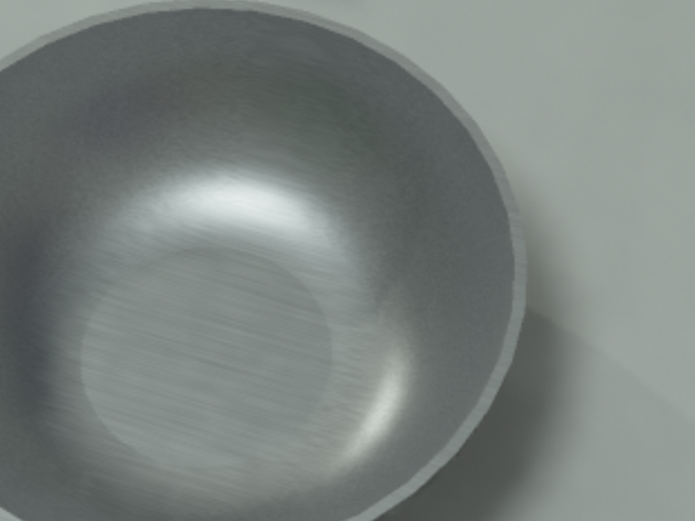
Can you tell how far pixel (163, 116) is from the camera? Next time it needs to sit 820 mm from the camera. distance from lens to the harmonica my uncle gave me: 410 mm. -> I'd estimate 783 mm.
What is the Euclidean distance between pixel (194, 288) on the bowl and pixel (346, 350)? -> Estimated: 43 mm.
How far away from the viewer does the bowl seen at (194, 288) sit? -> Estimated at 774 mm.
